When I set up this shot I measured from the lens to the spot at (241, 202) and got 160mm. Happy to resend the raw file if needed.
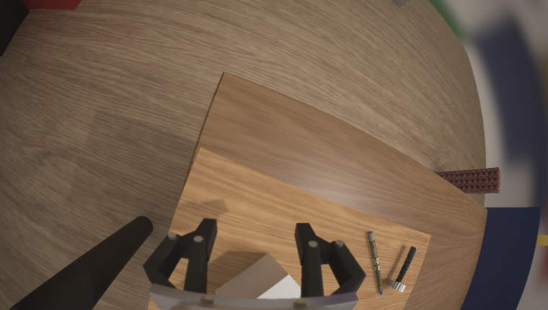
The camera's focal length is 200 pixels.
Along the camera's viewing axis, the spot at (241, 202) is 160mm out.
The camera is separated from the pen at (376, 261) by 200mm.
